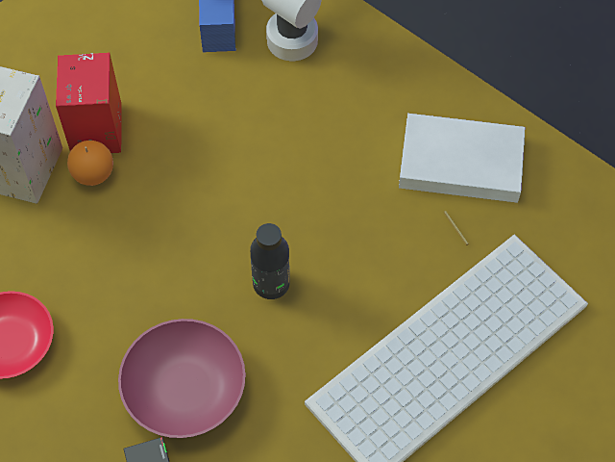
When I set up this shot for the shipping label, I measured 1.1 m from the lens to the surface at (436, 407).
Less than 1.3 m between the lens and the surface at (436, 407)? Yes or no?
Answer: Yes
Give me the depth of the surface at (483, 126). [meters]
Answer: Around 1.2 m
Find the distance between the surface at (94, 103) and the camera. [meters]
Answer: Around 1.2 m
